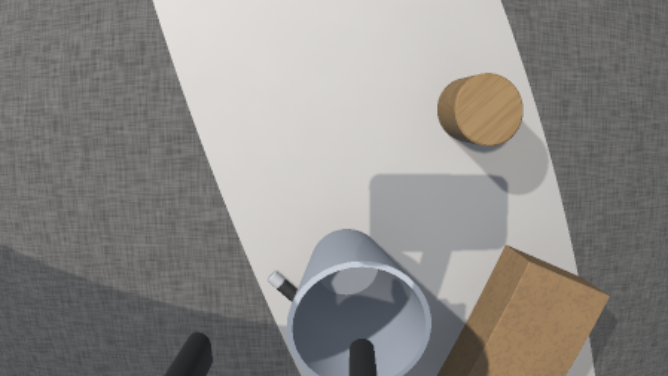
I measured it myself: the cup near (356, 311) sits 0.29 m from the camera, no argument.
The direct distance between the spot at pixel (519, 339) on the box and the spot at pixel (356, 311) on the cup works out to 0.11 m.
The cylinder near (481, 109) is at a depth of 0.26 m.
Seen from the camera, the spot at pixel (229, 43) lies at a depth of 0.29 m.
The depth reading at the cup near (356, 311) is 0.29 m.
